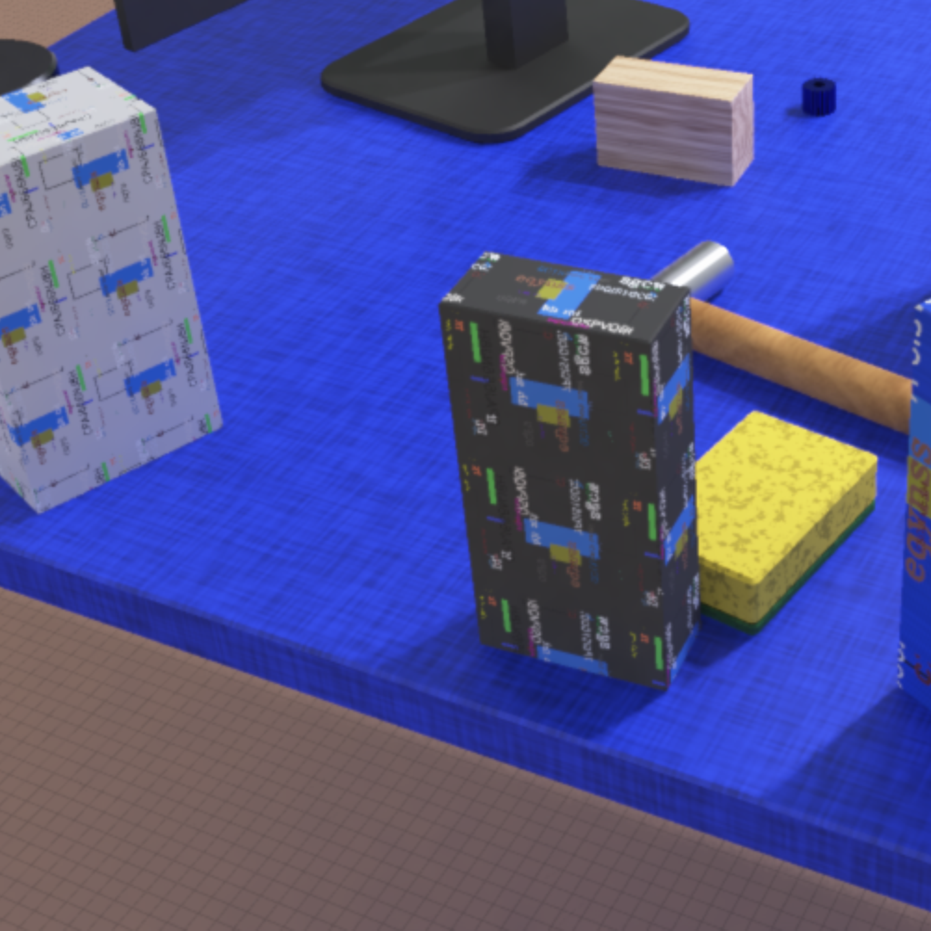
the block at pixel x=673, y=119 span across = 6.5 cm
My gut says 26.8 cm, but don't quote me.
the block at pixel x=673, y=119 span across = 6.5 cm
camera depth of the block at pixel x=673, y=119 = 107.7 cm
